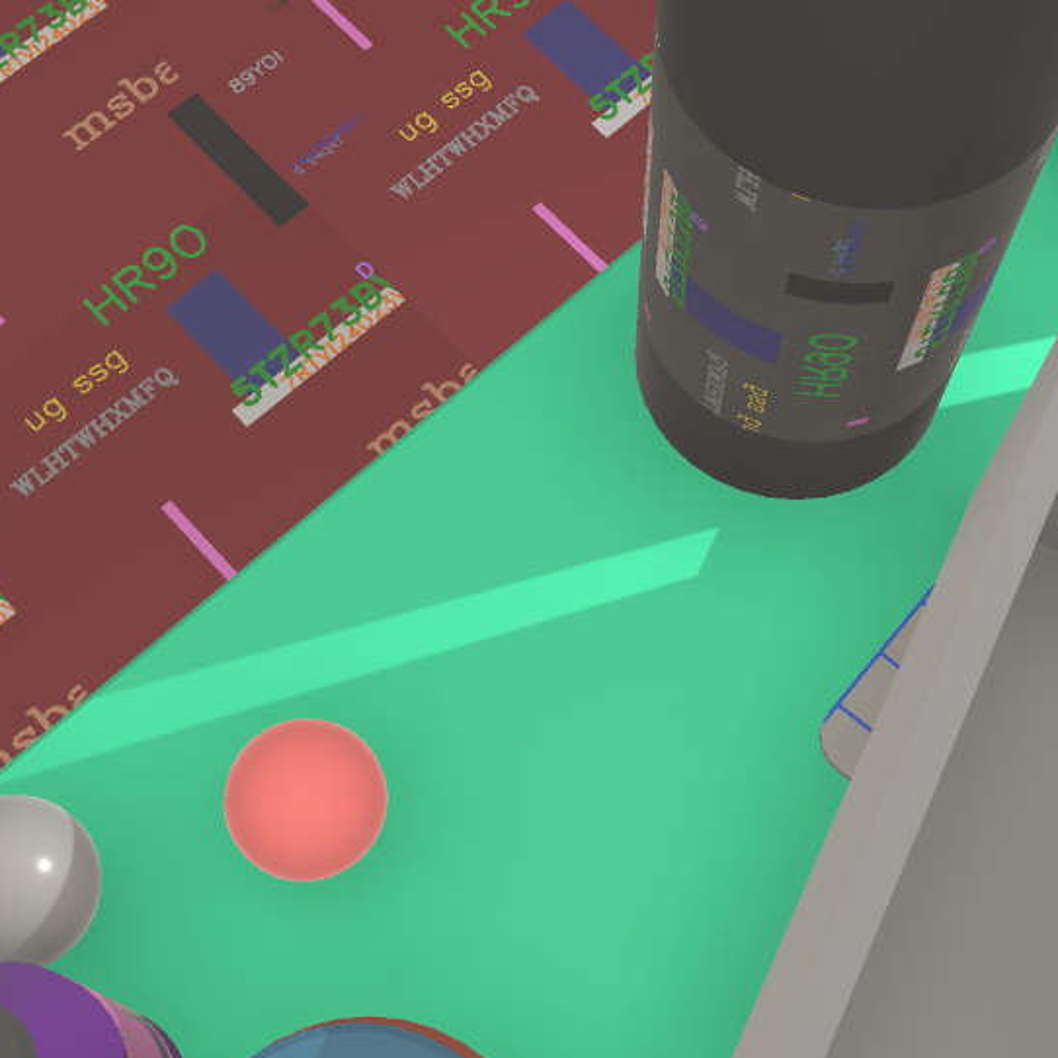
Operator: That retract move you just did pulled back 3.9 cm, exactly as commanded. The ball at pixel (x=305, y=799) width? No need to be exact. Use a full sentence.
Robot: The ball at pixel (x=305, y=799) has a width of 4 cm.
